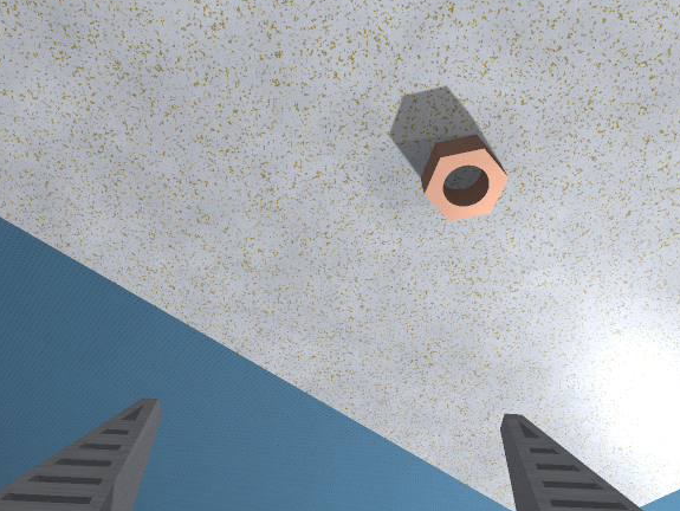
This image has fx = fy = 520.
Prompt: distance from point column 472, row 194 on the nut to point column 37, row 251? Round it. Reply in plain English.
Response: In the real scene, point column 472, row 194 on the nut and point column 37, row 251 are separated by 108 centimetres, point to point.

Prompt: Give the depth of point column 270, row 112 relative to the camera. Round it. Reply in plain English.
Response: Relative to the camera, point column 270, row 112 sits at a depth of 28 centimetres.

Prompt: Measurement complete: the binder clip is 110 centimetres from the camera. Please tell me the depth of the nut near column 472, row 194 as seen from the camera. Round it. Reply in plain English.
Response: Seen from the camera, the nut near column 472, row 194 lies at a depth of 29 centimetres.

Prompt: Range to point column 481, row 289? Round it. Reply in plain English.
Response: In camera coordinates, point column 481, row 289 has a depth of 34 centimetres.

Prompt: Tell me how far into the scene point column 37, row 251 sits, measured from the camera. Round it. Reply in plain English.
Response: Measured from the camera, point column 37, row 251 is 110 centimetres away.

